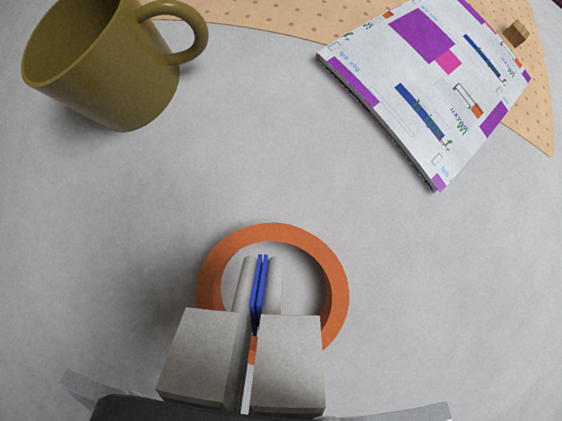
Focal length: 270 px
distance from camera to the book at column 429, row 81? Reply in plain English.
About 17.7 cm from the camera.
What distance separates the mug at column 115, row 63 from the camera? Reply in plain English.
Looks like 11.6 cm.
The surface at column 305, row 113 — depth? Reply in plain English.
About 18.9 cm from the camera.
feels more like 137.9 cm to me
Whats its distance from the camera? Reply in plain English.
Maybe 18.9 cm.
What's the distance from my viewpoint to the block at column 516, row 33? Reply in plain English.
Approximately 17.3 cm.
